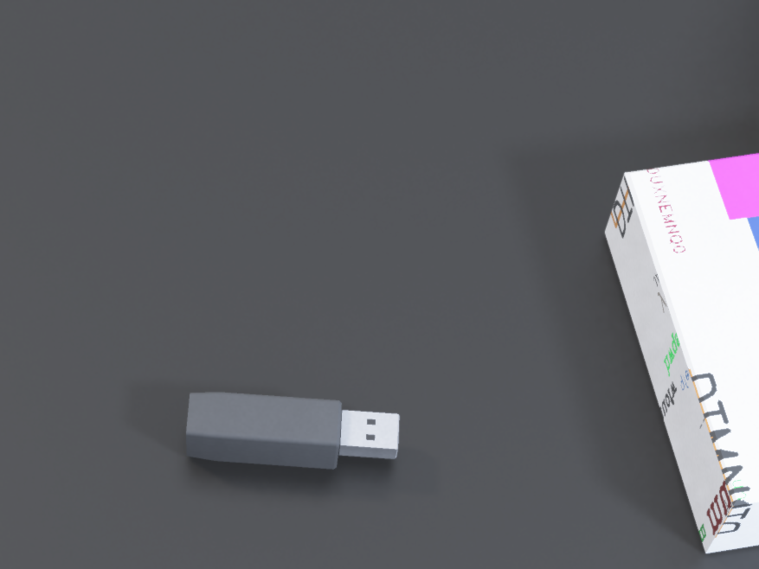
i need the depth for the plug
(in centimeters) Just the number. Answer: 39.8
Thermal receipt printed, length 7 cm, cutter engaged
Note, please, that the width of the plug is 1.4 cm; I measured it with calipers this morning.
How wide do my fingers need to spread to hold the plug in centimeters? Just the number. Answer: 1.4
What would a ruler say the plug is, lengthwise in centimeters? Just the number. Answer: 4.2
